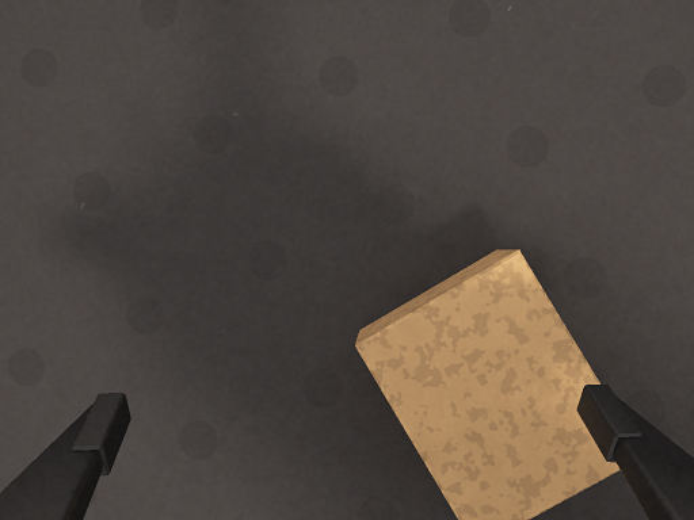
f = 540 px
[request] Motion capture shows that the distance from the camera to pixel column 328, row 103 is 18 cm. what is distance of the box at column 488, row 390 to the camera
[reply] 14.6 cm.
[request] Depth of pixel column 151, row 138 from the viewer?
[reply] 18.4 cm.
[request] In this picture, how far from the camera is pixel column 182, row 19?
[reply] 18.3 cm.
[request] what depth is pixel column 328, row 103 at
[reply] 18 cm.
